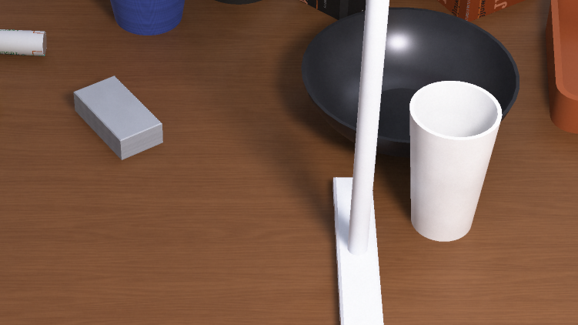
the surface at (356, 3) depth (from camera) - 1.347 metres.
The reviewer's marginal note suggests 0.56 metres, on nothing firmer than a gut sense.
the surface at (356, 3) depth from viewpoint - 1.347 metres.
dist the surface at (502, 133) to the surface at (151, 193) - 0.293 metres.
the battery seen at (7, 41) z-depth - 1.29 metres.
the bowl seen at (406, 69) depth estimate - 1.29 metres.
